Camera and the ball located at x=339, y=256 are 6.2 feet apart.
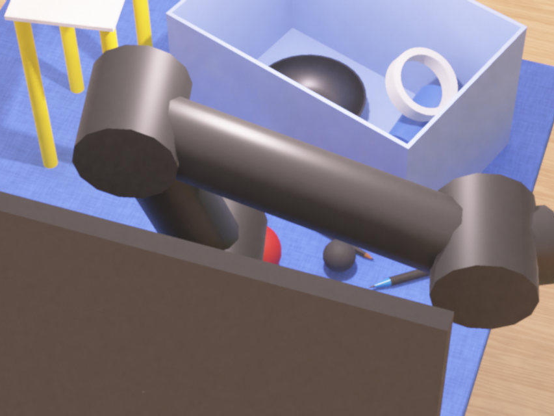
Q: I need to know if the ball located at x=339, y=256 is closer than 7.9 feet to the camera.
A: Yes.
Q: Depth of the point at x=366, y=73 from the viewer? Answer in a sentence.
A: The depth is 7 feet.
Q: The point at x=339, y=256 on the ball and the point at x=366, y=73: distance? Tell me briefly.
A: 1.2 feet
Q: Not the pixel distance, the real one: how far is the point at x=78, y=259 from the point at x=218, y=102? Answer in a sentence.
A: It comes to 2.3 feet.
